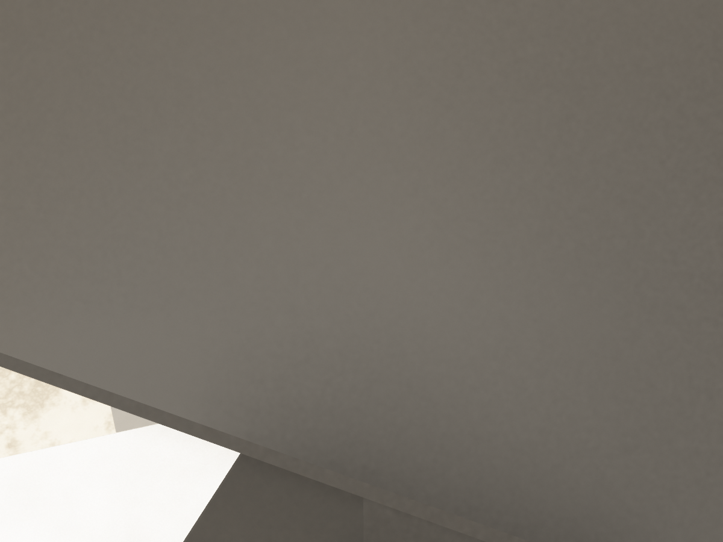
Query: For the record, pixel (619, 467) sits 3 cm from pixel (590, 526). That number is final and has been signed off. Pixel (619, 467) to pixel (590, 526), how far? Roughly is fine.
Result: 3 cm
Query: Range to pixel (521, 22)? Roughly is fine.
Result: around 27 cm
